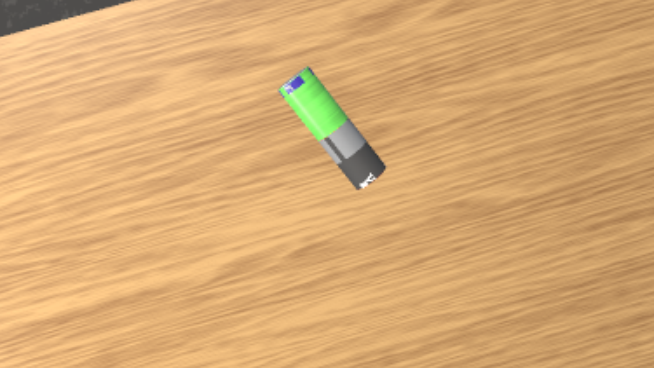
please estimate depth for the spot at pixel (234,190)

48.3 cm

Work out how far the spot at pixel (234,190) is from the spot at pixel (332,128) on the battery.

7 cm

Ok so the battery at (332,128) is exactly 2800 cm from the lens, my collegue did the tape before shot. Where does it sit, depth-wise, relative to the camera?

Roughly 45.6 cm. The 2800 cm figure must have the wrong number or unit.

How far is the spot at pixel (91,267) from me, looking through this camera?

49 cm

